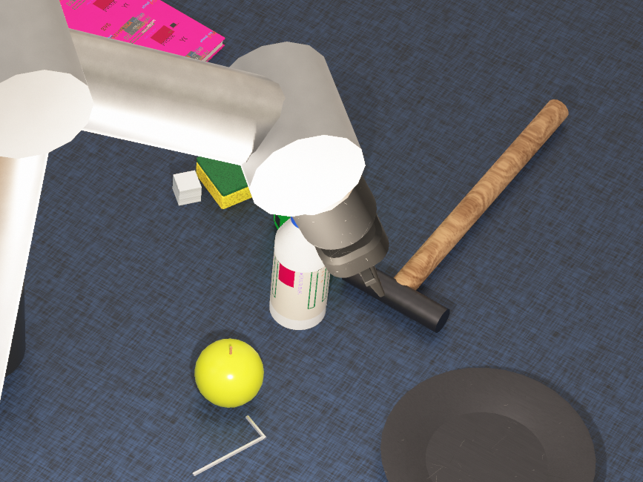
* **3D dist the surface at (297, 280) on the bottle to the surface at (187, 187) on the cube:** 20 cm
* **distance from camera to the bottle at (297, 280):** 282 cm
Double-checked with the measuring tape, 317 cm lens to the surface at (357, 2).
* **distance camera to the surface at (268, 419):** 281 cm
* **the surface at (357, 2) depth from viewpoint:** 317 cm
